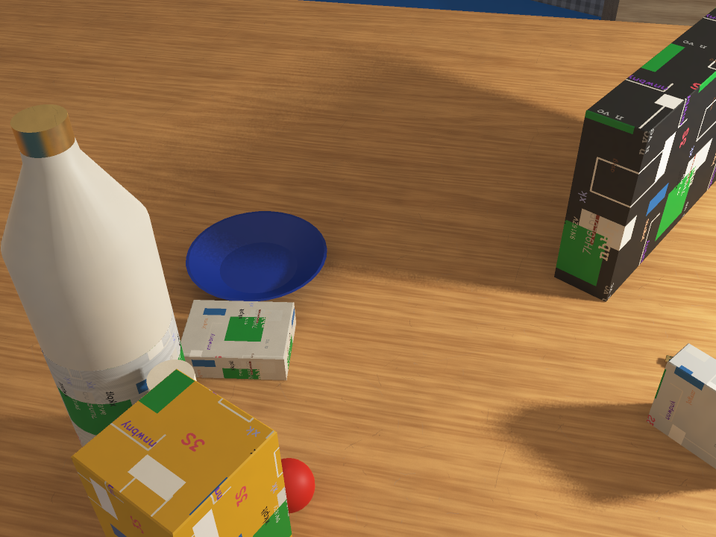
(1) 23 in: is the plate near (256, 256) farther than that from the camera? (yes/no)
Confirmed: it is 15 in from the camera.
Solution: No.
